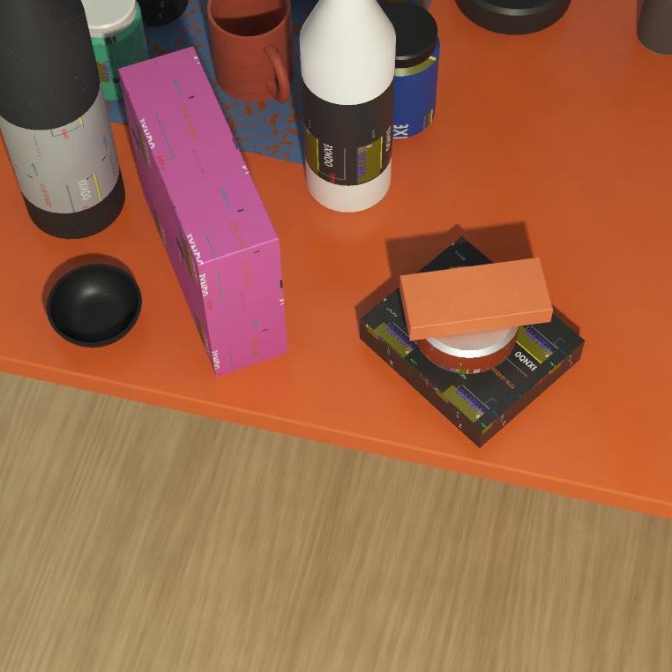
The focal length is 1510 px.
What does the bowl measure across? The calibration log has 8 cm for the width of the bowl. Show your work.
Actual size = 8.0 cm (your figure)
So the width is 8.0 cm.
